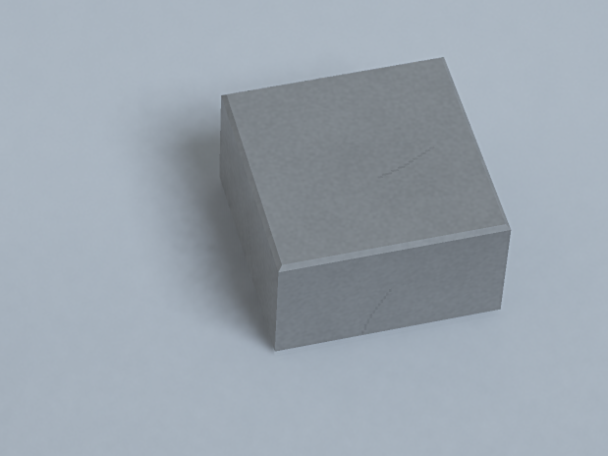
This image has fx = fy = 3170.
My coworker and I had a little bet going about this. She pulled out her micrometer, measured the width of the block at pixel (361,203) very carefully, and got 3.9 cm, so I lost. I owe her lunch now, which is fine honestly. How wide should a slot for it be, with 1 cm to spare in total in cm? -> 4.9 cm.
